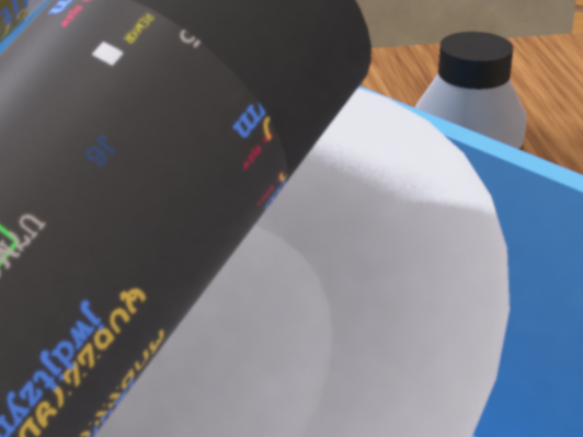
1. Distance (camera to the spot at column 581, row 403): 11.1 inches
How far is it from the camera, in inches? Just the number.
11.1
